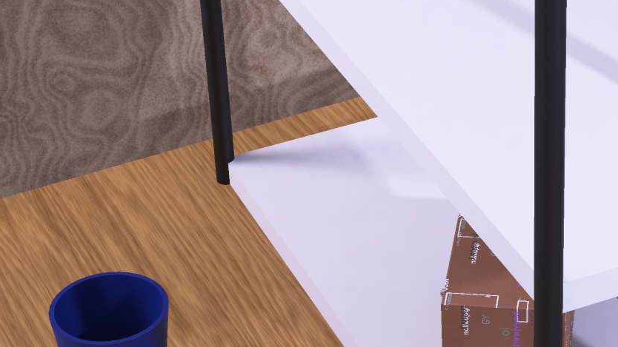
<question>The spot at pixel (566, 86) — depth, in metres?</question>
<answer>1.17 m</answer>
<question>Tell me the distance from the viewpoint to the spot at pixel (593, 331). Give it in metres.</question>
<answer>1.328 m</answer>
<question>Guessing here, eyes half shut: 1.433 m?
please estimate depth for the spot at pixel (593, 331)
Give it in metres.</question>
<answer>1.328 m</answer>
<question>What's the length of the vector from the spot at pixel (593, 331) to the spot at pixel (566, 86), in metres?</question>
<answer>0.216 m</answer>
